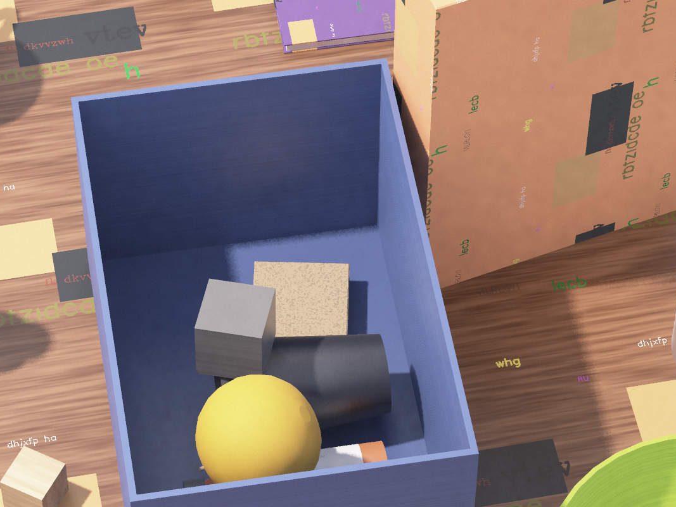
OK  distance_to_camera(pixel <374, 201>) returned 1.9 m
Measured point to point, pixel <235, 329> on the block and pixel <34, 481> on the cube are 0.16 m apart.
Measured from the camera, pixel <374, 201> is 1.9 m away.
